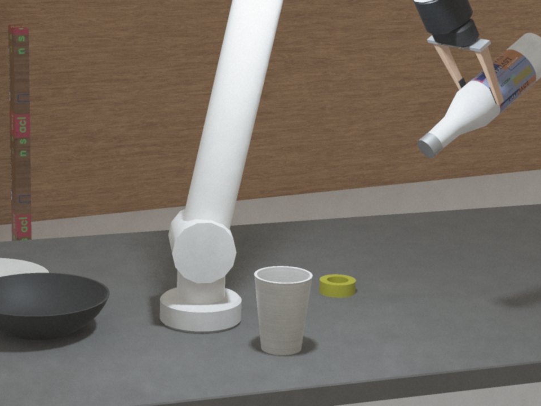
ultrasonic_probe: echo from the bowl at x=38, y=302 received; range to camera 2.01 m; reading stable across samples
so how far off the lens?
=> 2.01 m.
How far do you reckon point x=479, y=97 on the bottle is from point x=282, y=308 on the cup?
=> About 0.38 m.
